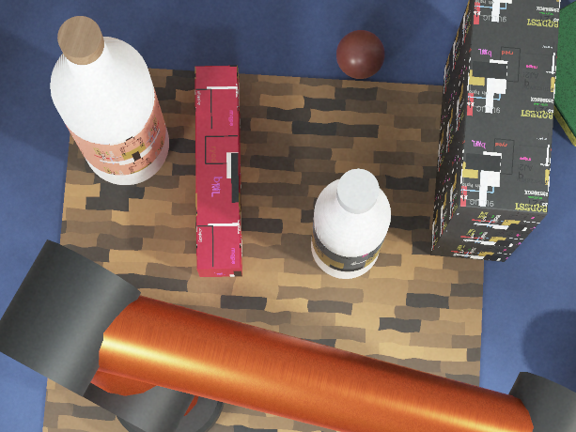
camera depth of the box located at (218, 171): 125 cm
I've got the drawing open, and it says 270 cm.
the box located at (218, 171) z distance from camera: 270 cm
